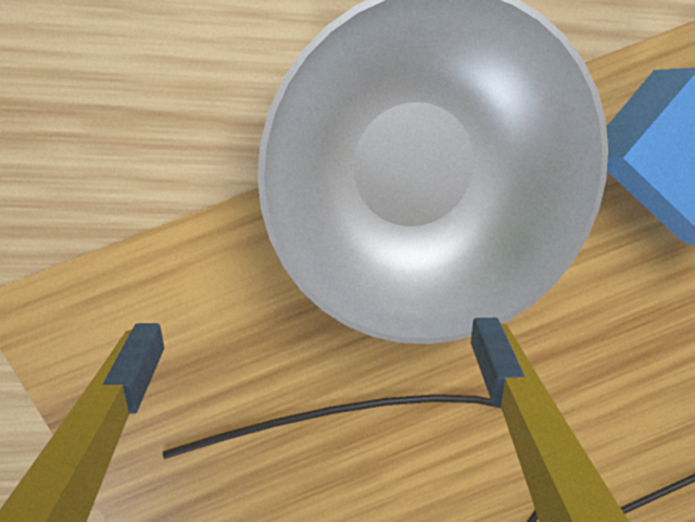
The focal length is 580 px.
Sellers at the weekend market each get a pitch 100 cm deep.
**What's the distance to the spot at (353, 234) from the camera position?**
32 cm

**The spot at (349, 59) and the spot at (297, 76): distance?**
3.6 cm

